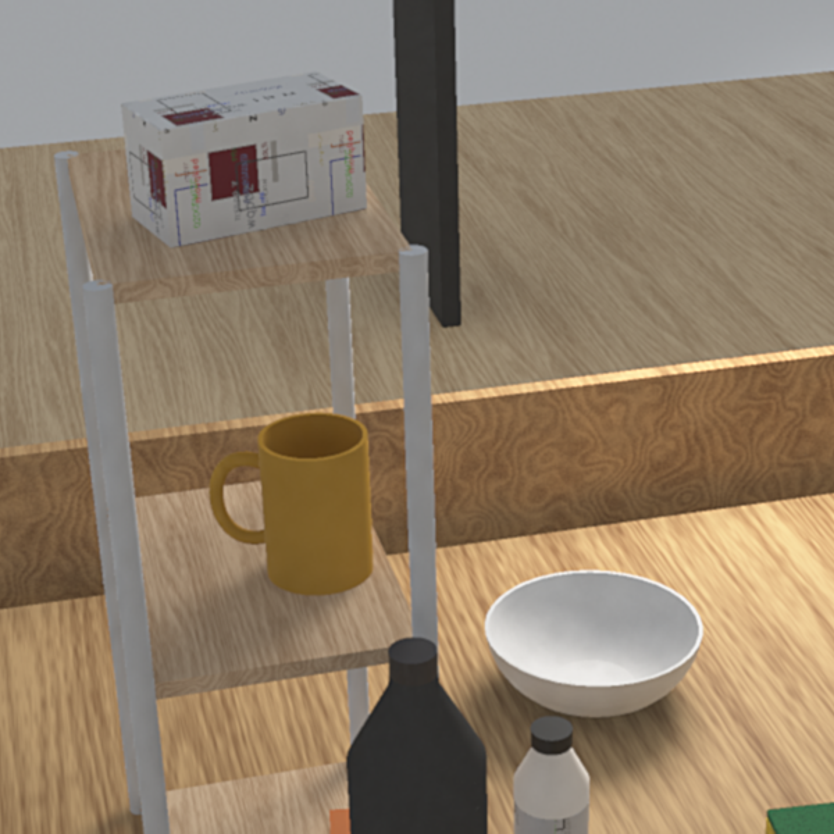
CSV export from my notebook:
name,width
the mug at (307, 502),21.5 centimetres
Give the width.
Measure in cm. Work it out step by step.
Real size = 21.5 cm, as given
So the width is 21.5 cm.
